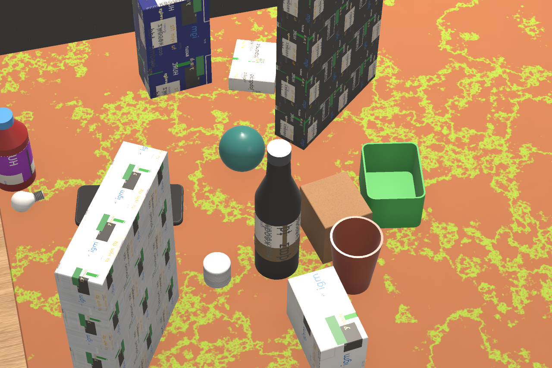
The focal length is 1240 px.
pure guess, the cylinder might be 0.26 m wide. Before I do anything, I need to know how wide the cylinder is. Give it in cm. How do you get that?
Depth ~ 164.2 cm
Opposite edges: (203, 270), (230, 270)
Size in pixels = 230 - 203 = 27 px
Actual size = depth * size in pixels / focal length = 164.2 * 27 / 1240 = 3.6 cm
